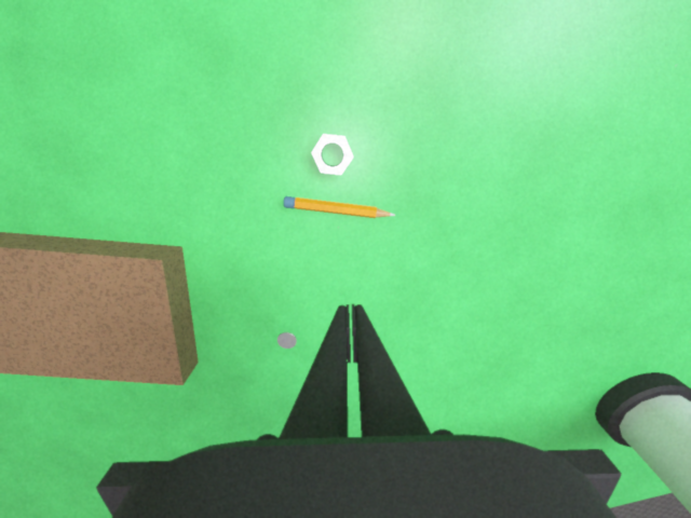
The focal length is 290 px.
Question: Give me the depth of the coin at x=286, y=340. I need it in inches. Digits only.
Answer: 11.2

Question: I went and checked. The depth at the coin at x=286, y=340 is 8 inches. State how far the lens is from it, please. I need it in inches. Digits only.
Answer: 8

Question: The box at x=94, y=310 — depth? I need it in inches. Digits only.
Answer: 6.7

